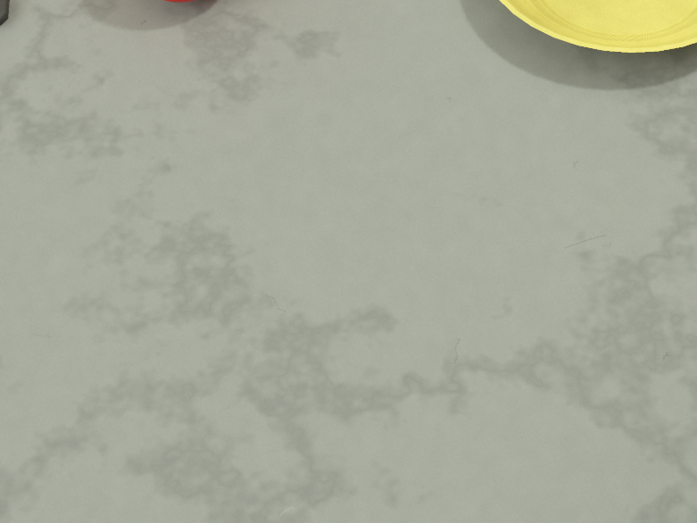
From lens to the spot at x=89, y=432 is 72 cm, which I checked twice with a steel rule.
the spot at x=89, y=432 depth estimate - 72 cm
